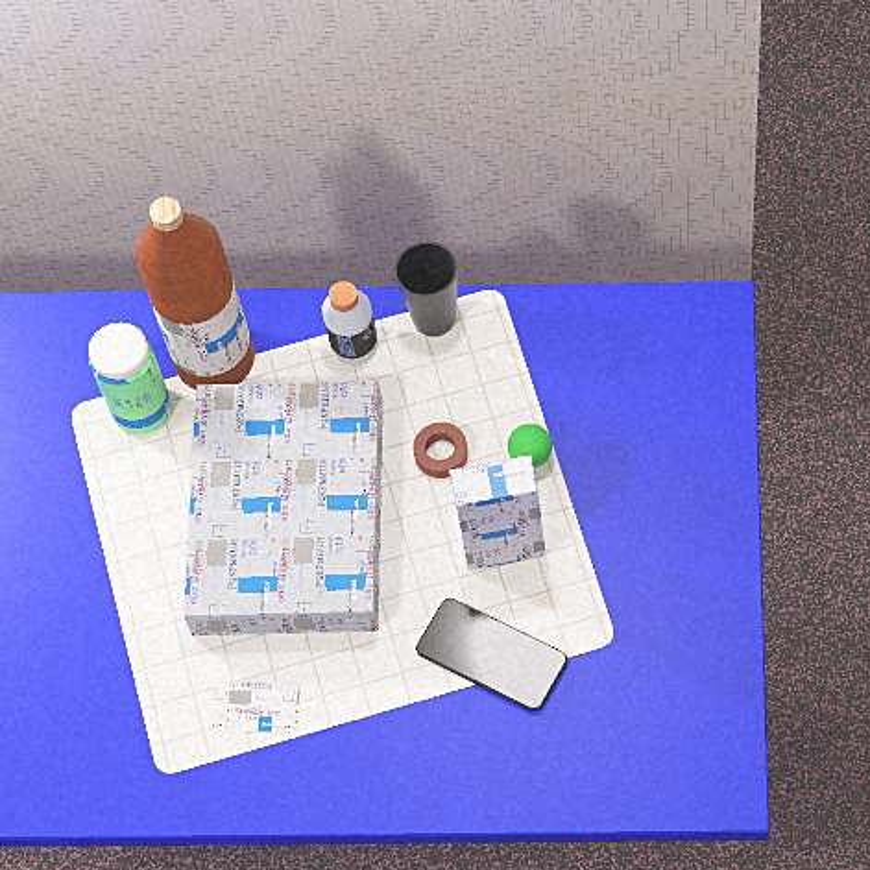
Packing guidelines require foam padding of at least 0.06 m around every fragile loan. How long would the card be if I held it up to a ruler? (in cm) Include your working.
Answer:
Distance from the camera ≈ 280.4 cm
Edges: (215, 705), (298, 708)
Size in the image = √((298 - 215)² + (708 - 705)²) = 83 px
Focal length ≈ 2740 px
Real size = distance from the camera × size in the image / focal length = 280.4 × 83 / 2740 = 8.5 cm
